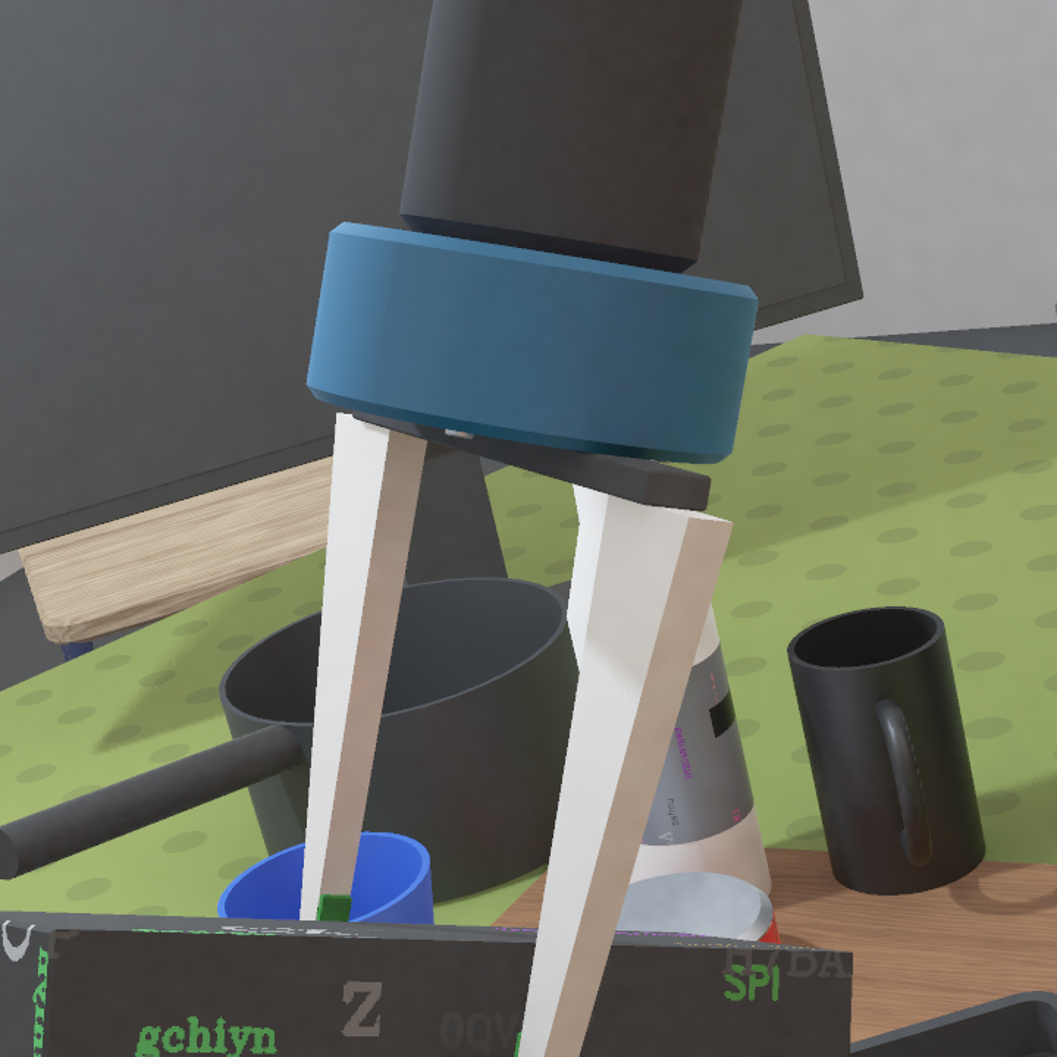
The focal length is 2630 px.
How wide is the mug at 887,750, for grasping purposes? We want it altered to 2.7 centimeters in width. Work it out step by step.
Depth ≈ 109.0 cm
Edges: (811, 766), (964, 736)
Apparent size = √((964 − 811)² + (766 − 736)²) = 156 px
Actual size = depth × apparent size ÷ focal length = 109.0 × 156 ÷ 2630 = 6.5 cm
